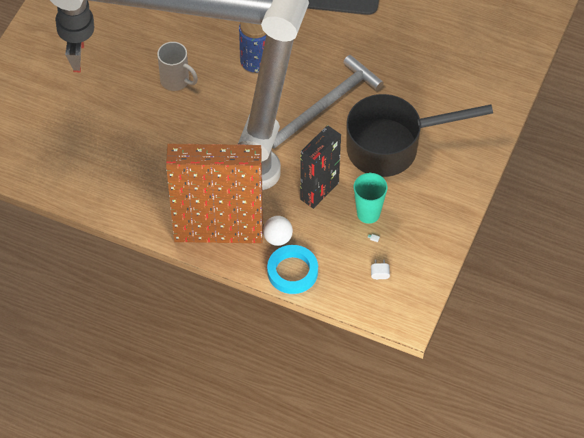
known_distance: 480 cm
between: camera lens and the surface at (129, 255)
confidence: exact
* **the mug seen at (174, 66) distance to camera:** 395 cm
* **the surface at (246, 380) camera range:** 460 cm
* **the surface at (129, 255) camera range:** 480 cm
